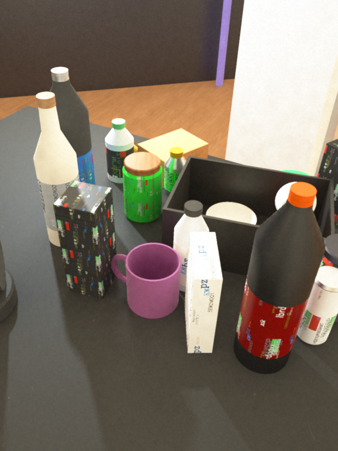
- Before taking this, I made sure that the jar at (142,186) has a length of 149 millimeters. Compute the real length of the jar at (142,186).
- 149 millimeters.
